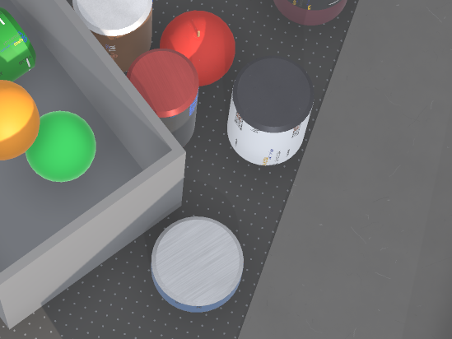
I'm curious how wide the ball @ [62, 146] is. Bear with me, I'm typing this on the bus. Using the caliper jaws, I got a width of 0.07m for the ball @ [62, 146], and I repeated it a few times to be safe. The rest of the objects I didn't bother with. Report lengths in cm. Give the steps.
True size ≈ 7.0 cm (from the question)
Answer: 7.0 cm
